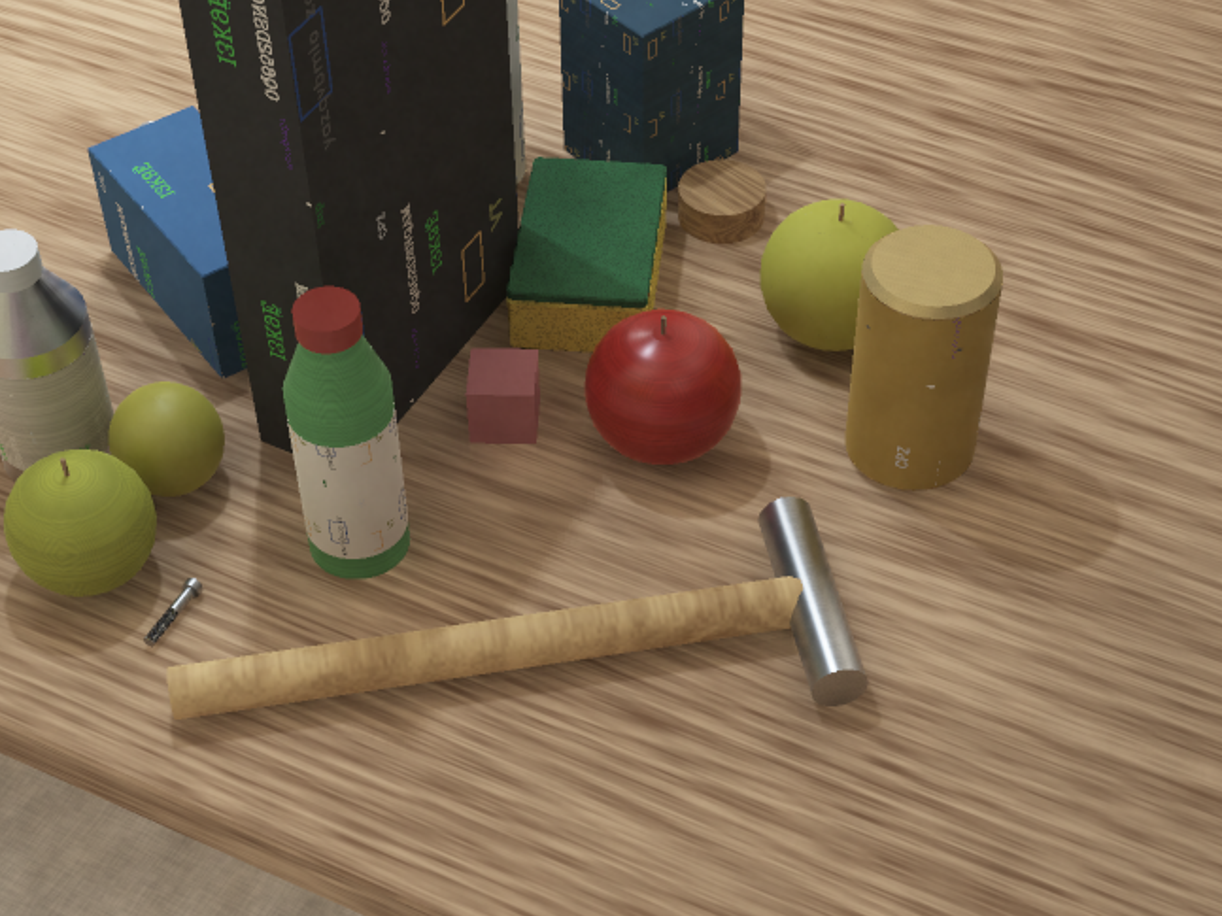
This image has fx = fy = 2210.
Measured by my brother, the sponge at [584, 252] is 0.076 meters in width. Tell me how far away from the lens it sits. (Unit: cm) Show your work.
Actual size ~ 7.6 cm (given)
Edge pixels: (516, 249), (659, 262)
Apparent size = sqrt((659 - 516)**2 + (262 - 249)**2) = 144 px
Depth = focal length * actual size / apparent size = 2210 * 7.6 / 144 = 116.6 cm
